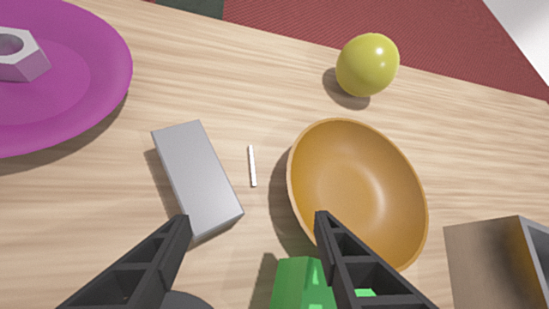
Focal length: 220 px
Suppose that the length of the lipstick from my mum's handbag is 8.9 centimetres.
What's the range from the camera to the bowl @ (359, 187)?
approximately 20.8 centimetres
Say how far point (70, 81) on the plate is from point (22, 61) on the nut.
approximately 2.5 centimetres
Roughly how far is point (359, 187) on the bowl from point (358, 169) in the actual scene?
approximately 1.9 centimetres
